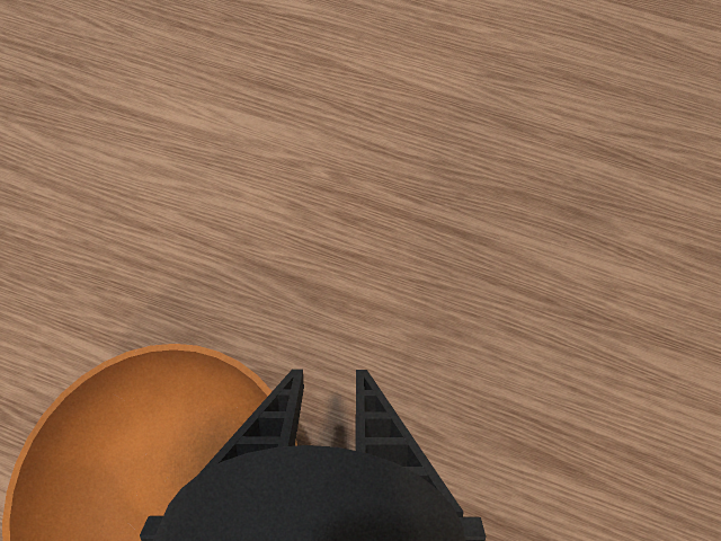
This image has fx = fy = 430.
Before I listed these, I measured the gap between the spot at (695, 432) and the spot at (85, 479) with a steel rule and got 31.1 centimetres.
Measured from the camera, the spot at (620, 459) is 22.3 centimetres away.
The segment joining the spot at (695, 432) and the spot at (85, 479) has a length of 31.1 centimetres.
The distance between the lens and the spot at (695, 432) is 22.7 centimetres.
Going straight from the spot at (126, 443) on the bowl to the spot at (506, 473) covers 19.4 centimetres.
